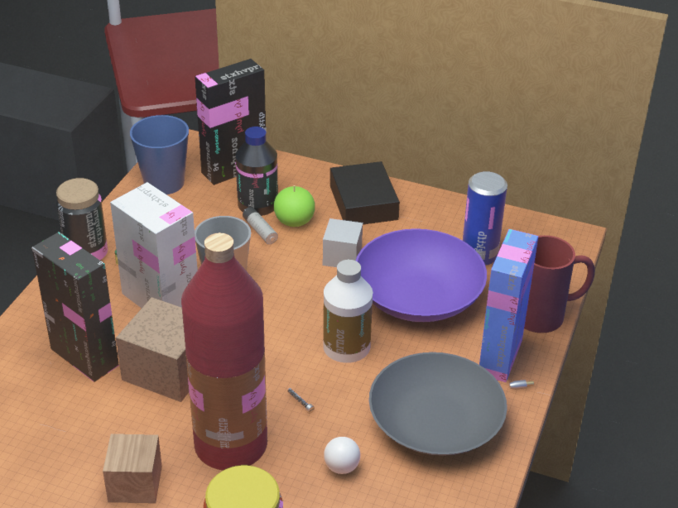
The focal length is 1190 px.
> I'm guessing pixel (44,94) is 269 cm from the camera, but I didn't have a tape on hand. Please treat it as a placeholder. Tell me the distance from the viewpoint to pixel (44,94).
297 cm
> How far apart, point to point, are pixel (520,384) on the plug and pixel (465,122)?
62 cm
